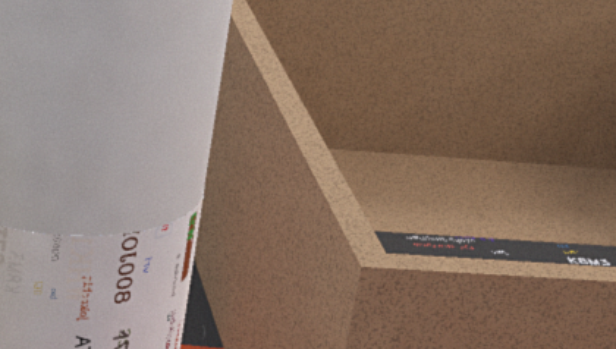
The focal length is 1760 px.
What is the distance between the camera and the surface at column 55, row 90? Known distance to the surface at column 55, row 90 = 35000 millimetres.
Roughly 447 millimetres. The 35000 millimetres figure must have the wrong number or unit.

